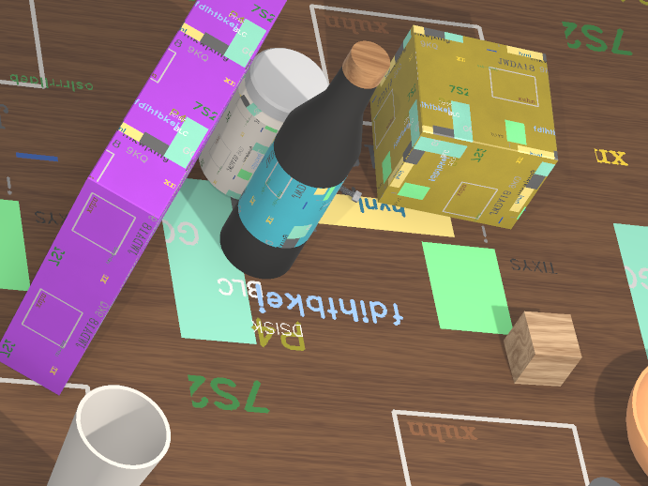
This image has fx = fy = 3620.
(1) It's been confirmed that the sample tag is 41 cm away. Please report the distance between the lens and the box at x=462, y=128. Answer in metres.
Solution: 2.76 meters
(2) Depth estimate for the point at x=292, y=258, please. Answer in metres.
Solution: 2.71 meters
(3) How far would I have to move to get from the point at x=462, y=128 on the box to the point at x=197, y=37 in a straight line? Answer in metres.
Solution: 0.3 meters
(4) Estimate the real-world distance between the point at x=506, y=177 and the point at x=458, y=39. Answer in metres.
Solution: 0.12 meters
